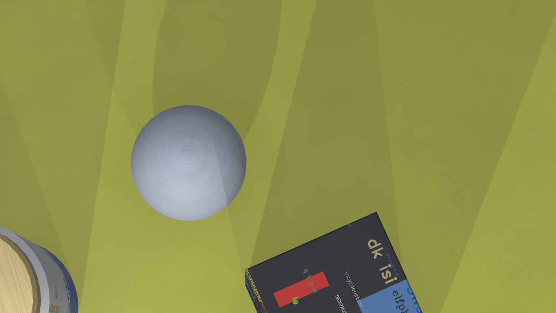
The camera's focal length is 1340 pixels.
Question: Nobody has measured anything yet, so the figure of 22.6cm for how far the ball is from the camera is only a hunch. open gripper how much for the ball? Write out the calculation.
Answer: Distance ≈ 76.2 cm
Opposite edges: (142, 195), (236, 129)
Apparent size = √((236 - 142)² + (195 - 129)²) = 115 px
Physical size = distance · apparent size / focal length = 76.2 · 115 / 1340 = 6.5 cm
